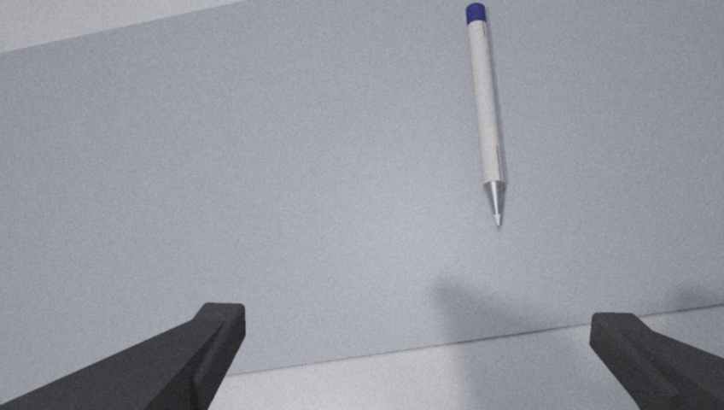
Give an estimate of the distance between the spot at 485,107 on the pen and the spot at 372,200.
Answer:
2.7 inches
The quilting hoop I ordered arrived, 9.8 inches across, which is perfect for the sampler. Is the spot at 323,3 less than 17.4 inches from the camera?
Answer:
yes
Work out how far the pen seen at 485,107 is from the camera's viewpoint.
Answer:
10.8 inches
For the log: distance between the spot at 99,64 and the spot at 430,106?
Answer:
7.5 inches
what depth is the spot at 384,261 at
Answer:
10.5 inches
